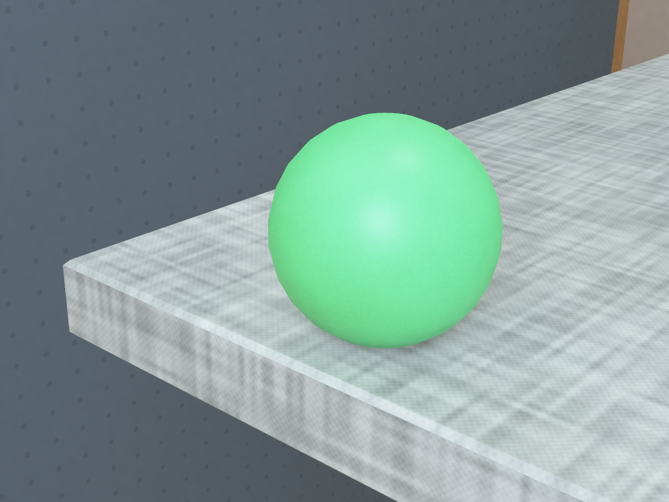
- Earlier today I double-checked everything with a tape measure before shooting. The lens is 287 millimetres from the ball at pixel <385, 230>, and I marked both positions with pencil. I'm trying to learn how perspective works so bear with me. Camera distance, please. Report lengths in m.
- It's 0.287 metres.
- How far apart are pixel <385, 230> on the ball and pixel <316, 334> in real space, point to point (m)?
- I get 0.064 metres.
